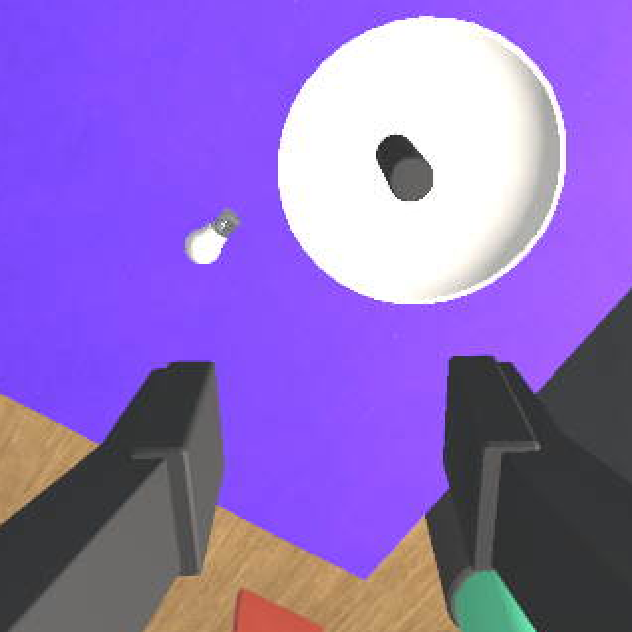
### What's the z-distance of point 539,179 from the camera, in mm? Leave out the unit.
386

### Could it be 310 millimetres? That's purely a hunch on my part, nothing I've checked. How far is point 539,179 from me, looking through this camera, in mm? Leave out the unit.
386

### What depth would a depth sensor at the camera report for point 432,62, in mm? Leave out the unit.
370

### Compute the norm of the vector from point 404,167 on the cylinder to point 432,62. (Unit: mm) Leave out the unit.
82

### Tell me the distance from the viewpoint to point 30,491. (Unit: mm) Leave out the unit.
1647

